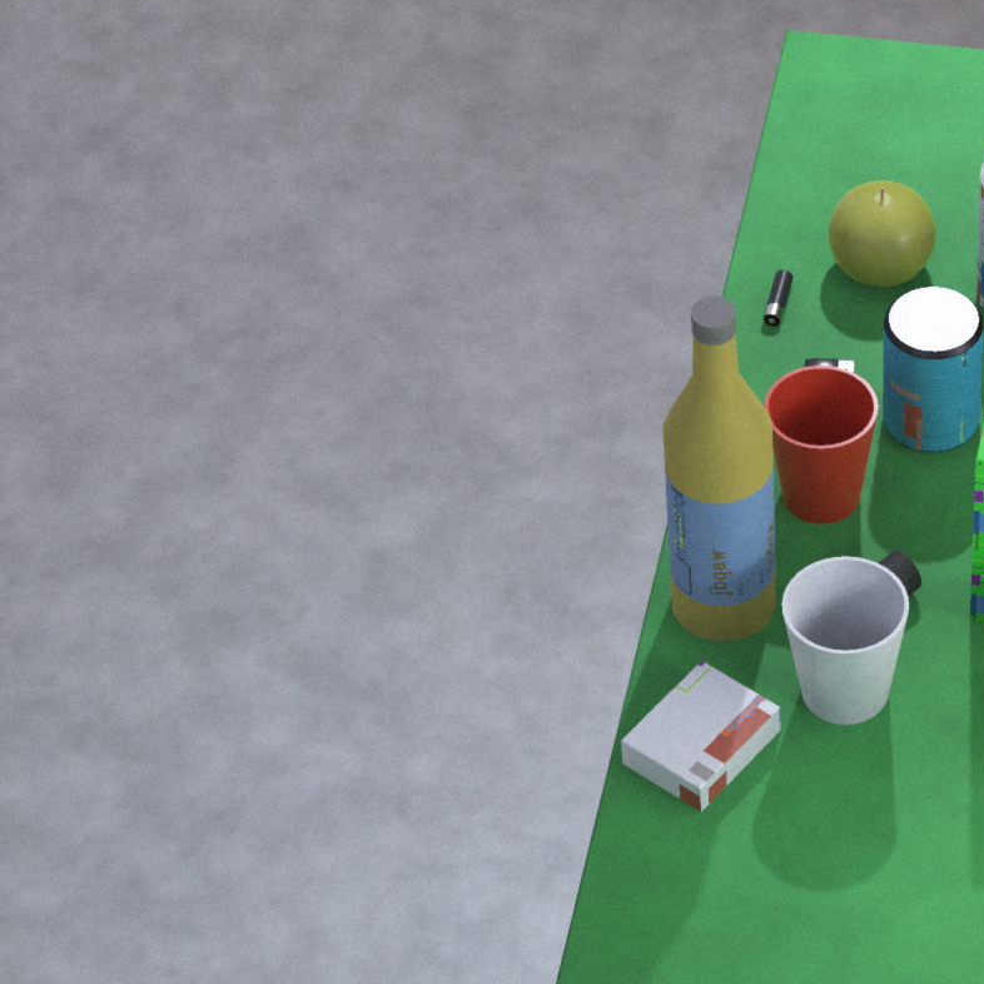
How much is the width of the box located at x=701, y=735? approx. 0.1 m
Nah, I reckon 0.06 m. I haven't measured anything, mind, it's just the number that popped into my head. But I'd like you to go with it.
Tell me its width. approx. 0.1 m
